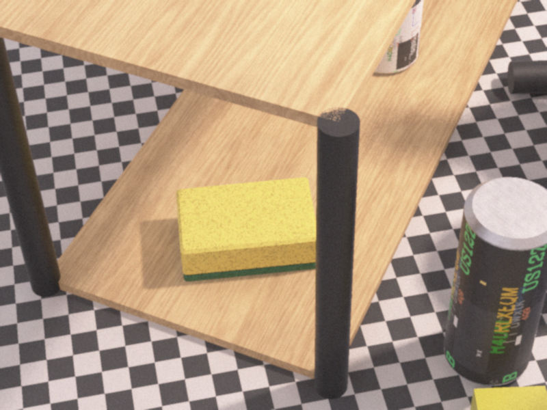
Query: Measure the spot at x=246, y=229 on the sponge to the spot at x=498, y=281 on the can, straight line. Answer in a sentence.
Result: Taking depth into account, the spot at x=246, y=229 on the sponge and the spot at x=498, y=281 on the can are 183 mm apart.
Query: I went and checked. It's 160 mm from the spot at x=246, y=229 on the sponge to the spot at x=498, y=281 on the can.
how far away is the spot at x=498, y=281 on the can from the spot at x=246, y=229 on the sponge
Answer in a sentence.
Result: In the real scene, the spot at x=246, y=229 on the sponge and the spot at x=498, y=281 on the can are separated by 160 mm, point to point.
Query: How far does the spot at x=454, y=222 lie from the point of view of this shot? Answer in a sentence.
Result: The depth at the spot at x=454, y=222 is 697 mm.
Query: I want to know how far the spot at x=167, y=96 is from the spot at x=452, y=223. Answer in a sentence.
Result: The 3D distance between the spot at x=167, y=96 and the spot at x=452, y=223 comes to 215 mm.
